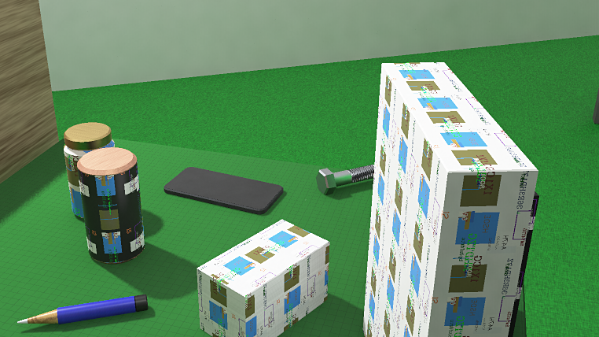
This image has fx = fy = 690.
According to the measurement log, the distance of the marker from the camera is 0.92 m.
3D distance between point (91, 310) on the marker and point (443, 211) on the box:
0.56 m
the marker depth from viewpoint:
0.92 m
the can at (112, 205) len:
0.17 m
